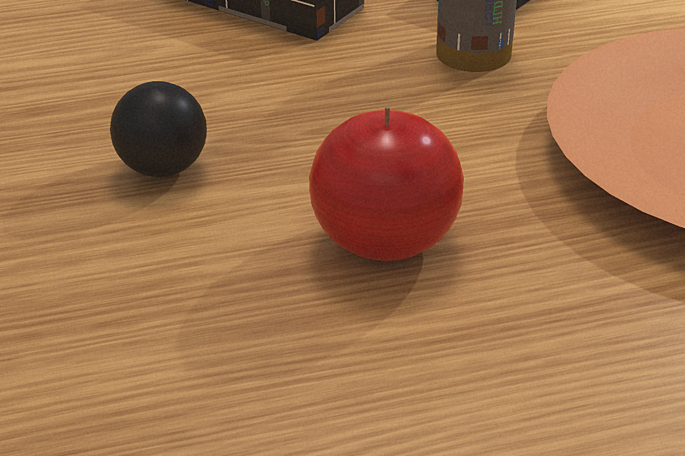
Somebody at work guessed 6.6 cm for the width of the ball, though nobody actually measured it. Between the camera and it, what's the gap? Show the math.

True size ≈ 5.5 cm
Endpoints: (124, 95), (192, 163)
Size in pixels = sqrt((192 - 124)^2 + (163 - 95)^2) = 96 px
Focal length ≈ 1160 px
Distance = focal length * true size / size in pixels = 1160 * 5.5 / 96 = 66.5 cm
